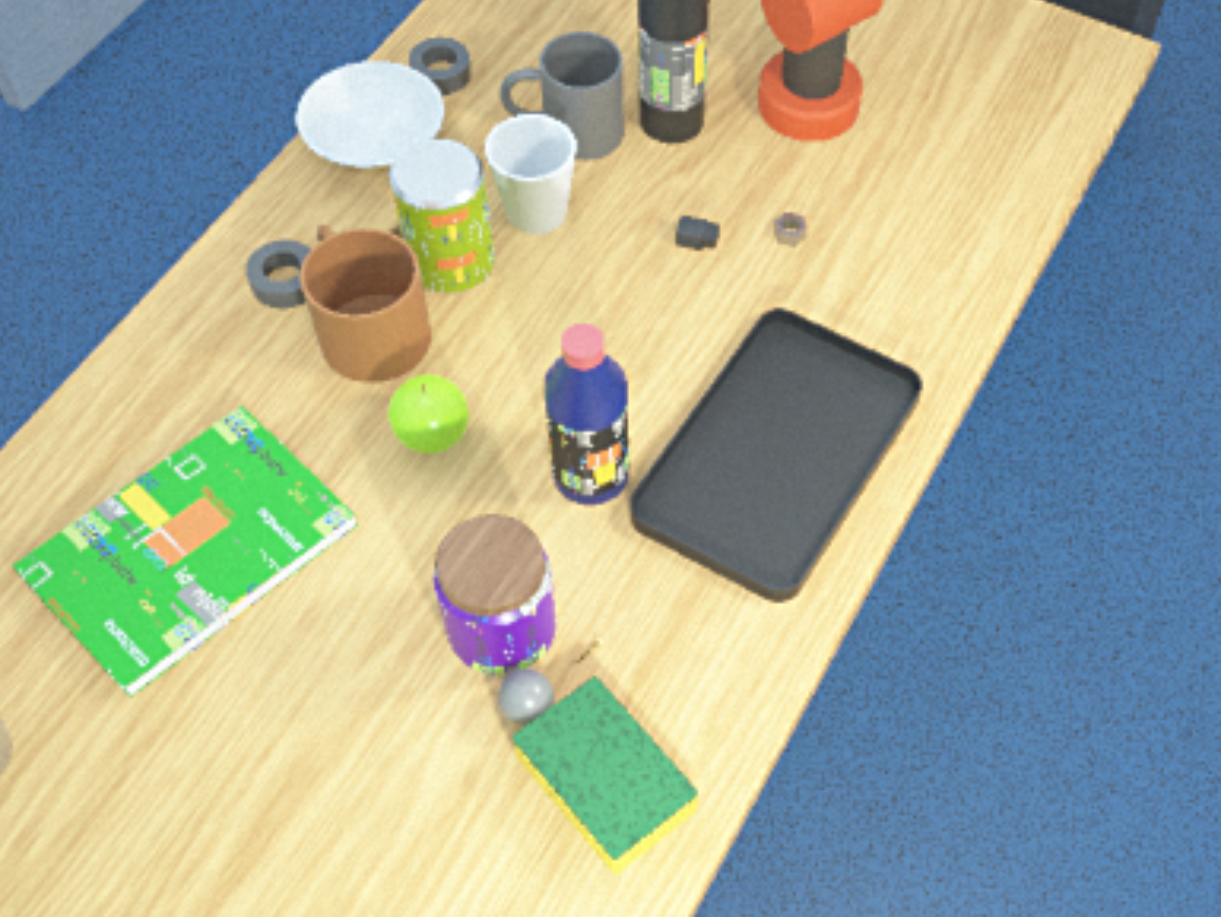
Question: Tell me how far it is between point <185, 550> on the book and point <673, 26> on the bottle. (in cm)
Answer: Roughly 57.5 cm

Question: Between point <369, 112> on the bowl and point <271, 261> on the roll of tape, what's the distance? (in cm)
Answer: Roughly 19.3 cm

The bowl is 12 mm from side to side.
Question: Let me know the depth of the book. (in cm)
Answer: Roughly 112.3 cm

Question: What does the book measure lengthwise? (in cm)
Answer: Roughly 20.4 cm

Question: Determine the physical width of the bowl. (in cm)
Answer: About 12.5 cm, going by the photo. Is 12 mm a typo?

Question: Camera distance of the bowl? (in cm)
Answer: Roughly 137.2 cm

